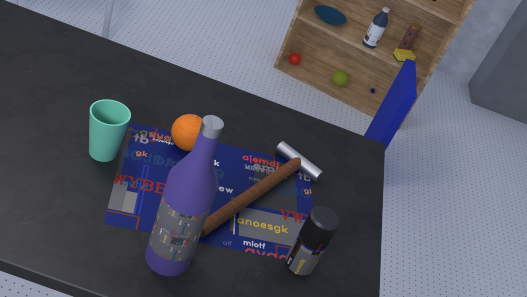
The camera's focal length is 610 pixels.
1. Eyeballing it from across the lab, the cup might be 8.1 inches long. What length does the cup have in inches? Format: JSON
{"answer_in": 4.5}
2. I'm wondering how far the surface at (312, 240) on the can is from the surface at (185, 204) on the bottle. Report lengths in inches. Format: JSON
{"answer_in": 9.7}
